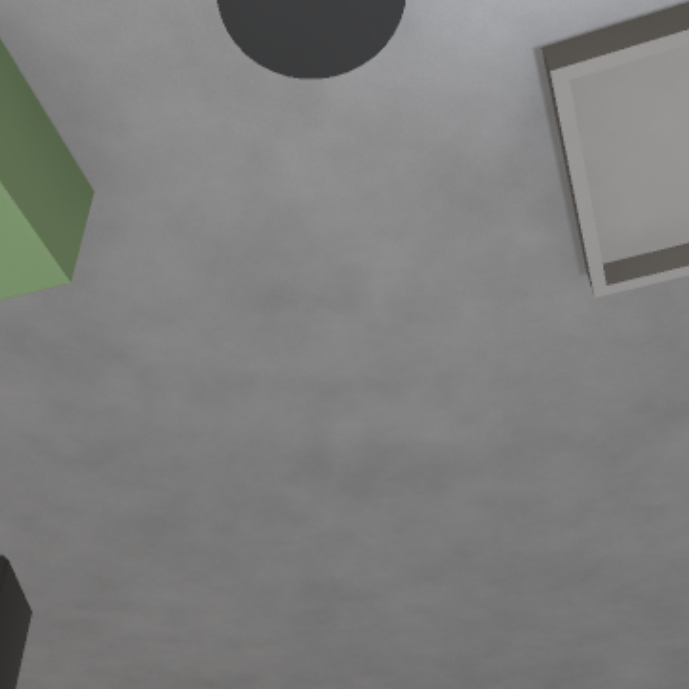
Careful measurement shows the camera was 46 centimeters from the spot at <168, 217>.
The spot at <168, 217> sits 46 centimeters from the camera.
